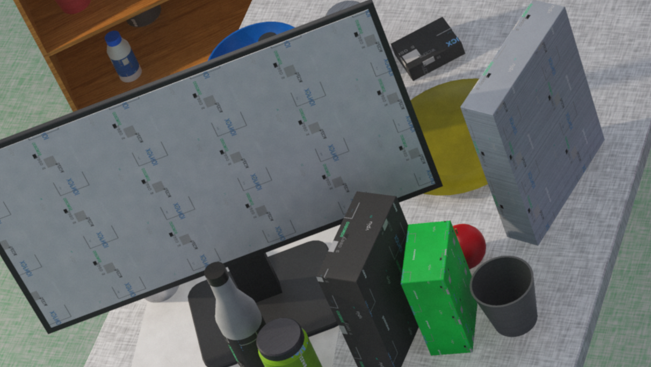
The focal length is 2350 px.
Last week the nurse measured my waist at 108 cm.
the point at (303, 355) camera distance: 318 cm
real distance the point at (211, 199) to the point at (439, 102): 49 cm
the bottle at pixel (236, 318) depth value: 319 cm
